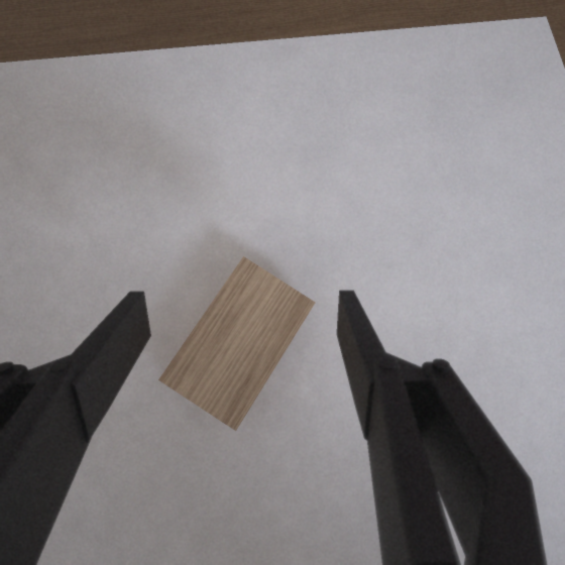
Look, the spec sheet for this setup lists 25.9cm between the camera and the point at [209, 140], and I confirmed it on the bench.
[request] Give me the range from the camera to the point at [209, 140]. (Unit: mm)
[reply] It's 259 mm.
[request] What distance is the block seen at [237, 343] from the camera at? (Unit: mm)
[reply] That's 207 mm.
